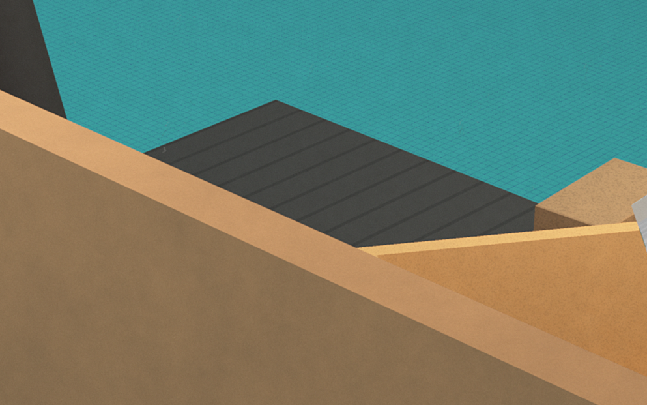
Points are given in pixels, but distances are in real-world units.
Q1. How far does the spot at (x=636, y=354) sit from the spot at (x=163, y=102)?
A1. 209.9 cm.

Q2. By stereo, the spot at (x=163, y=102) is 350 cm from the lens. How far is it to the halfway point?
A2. 175 cm.

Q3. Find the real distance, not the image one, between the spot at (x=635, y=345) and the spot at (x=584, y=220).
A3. 9.4 cm.

